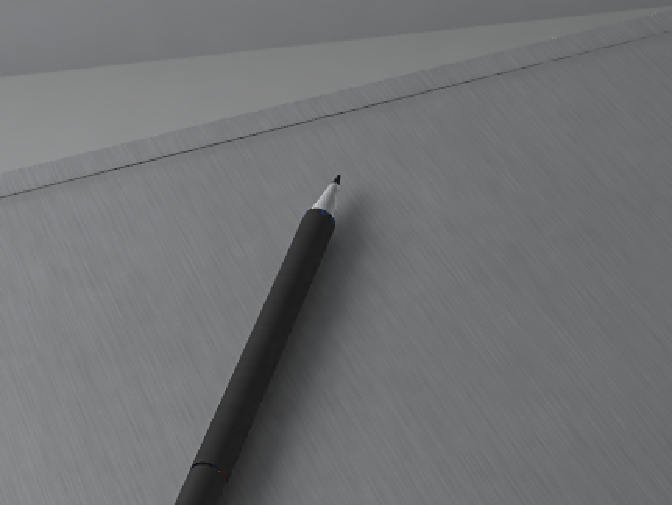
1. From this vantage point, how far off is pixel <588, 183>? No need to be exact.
0.48 metres
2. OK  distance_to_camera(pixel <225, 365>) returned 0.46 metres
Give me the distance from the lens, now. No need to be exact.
0.46 metres
